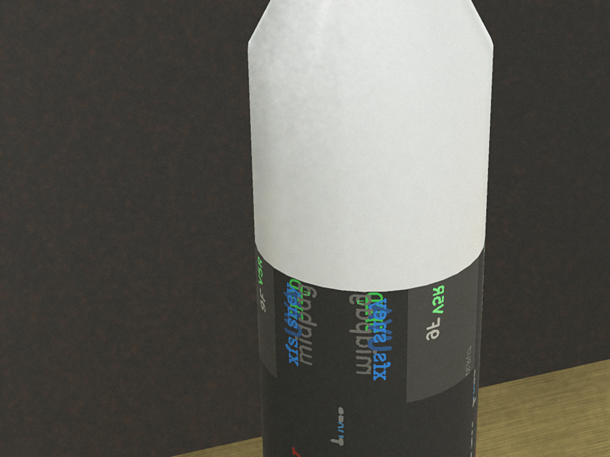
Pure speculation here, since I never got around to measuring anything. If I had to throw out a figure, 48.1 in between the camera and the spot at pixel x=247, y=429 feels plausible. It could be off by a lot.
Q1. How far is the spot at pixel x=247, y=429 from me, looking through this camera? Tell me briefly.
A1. In camera coordinates, the spot at pixel x=247, y=429 has a depth of 44.9 in.

